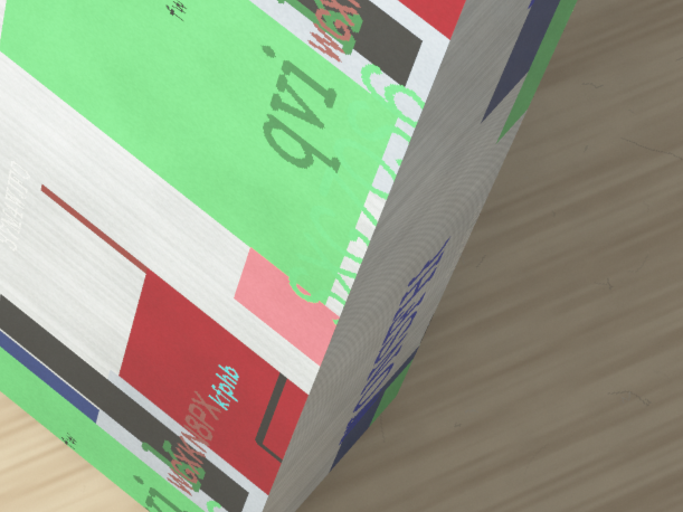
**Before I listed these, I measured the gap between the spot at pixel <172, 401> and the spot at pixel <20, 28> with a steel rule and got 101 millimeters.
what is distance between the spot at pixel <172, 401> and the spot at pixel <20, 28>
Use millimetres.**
101

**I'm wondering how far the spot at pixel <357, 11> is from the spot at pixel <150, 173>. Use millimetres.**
93

